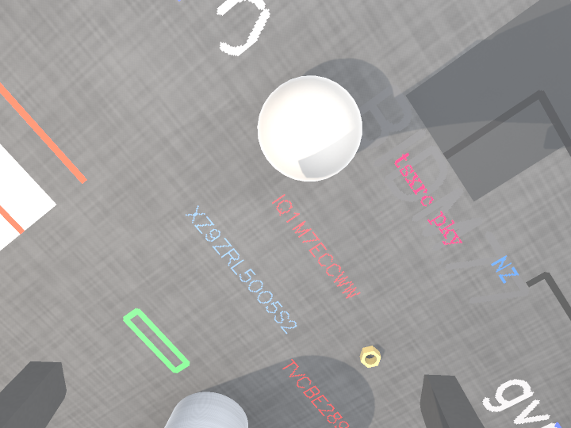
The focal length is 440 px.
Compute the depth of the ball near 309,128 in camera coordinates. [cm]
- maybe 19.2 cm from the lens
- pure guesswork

16.1 cm

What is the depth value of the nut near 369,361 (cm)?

24 cm

